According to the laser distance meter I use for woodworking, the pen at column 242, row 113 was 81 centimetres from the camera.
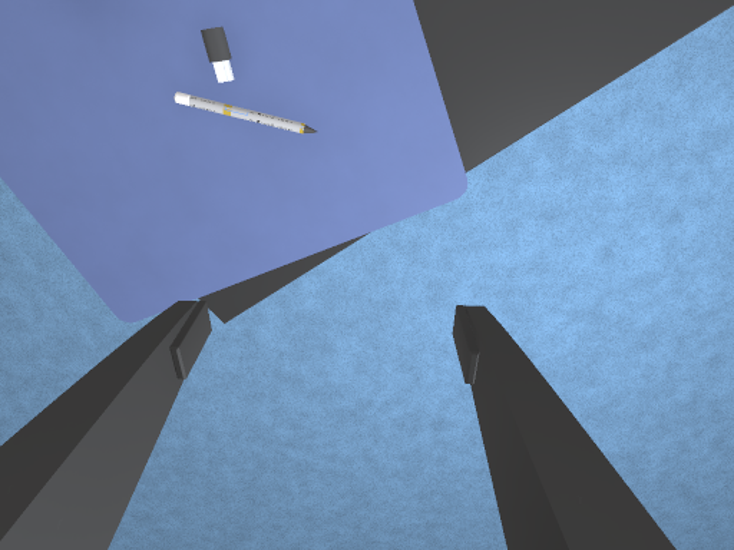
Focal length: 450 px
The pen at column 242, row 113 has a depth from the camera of 81 centimetres.
